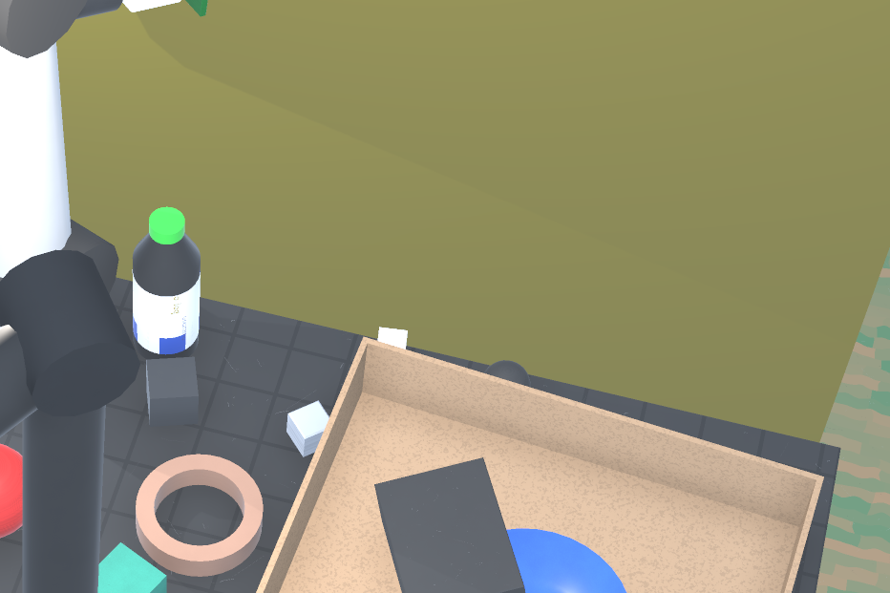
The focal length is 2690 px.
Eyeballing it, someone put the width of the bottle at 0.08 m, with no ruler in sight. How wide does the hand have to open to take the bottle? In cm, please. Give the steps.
Distance ≈ 228.1 cm
Edge pixels: (133, 283), (200, 283)
Span in the image = 200 - 133 = 67 px
Physical span = distance · span in the image / focal length = 228.1 · 67 / 2690 = 5.7 cm
